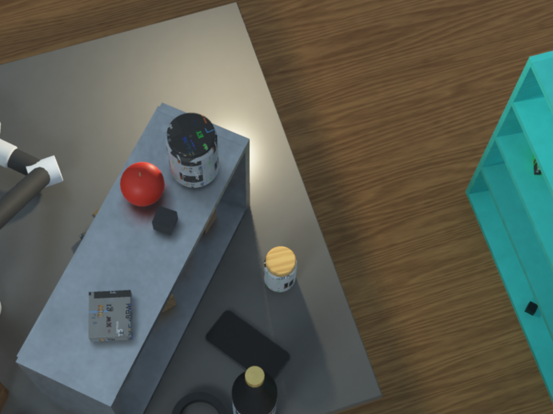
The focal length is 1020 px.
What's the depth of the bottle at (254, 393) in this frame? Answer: 1.64m from the camera.
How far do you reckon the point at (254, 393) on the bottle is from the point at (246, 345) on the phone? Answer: Close to 0.27m.
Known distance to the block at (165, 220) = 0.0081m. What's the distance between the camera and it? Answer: 0.0081m can't be right. It looks like about 1.67m.
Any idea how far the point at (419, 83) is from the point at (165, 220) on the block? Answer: My estimate is 1.6m.
